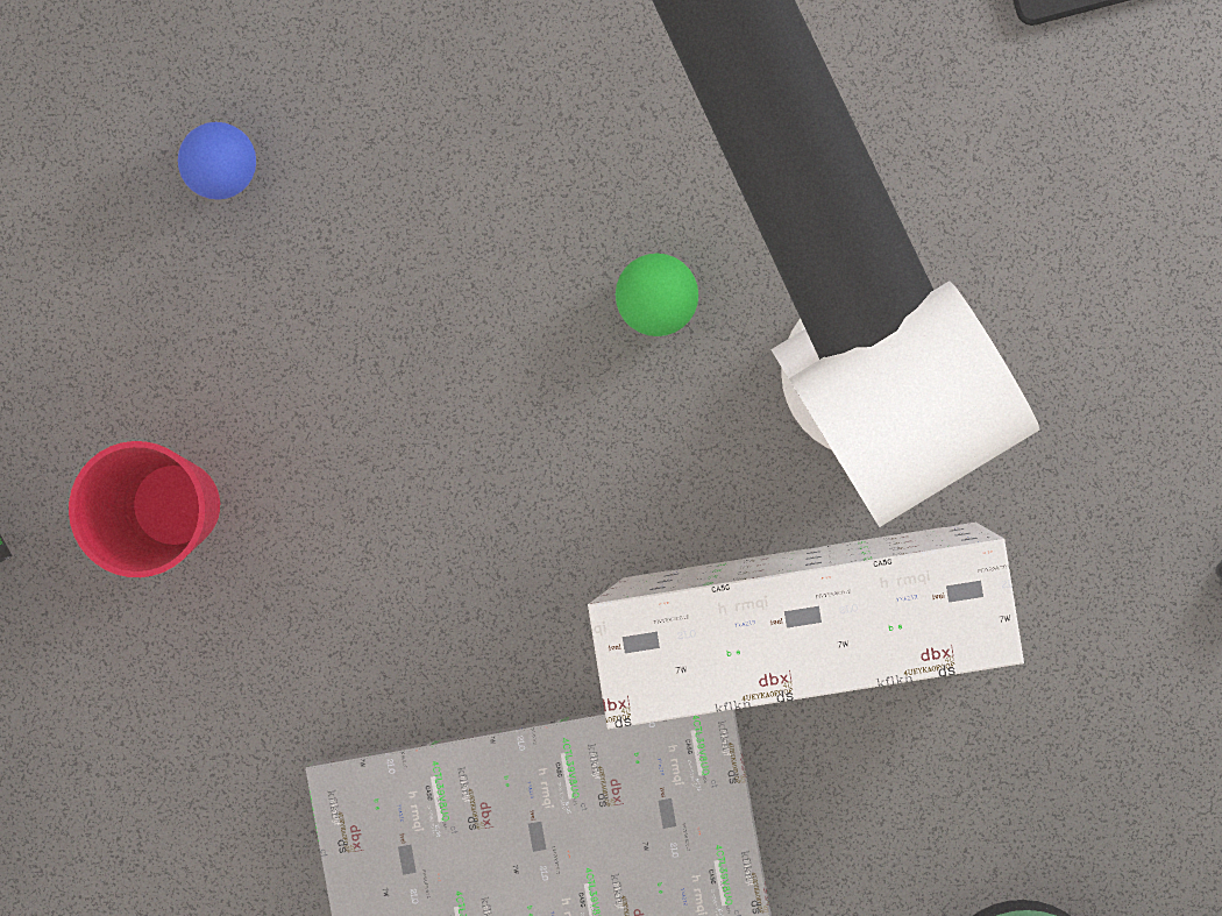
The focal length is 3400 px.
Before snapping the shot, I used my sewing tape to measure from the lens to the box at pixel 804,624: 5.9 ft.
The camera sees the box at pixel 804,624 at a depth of 5.9 ft.
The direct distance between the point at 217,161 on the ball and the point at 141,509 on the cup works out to 0.7 ft.
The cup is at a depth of 7 ft.
